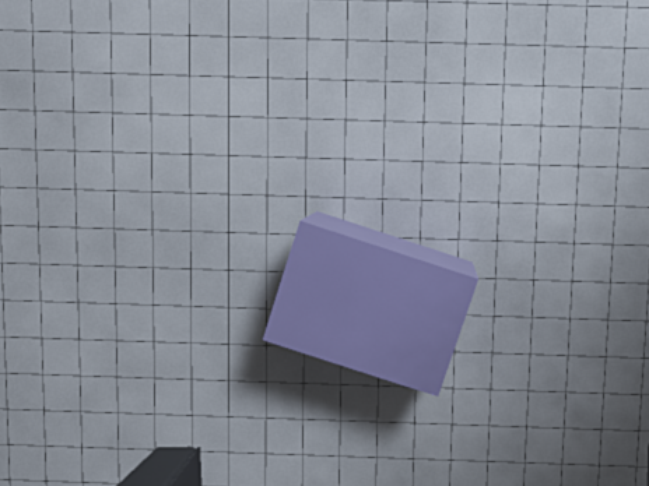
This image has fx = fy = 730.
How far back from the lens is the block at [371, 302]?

Around 27.6 cm

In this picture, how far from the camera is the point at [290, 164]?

Around 31.6 cm

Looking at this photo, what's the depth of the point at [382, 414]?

Around 32.4 cm

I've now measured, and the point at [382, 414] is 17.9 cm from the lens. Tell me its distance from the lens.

17.9 cm

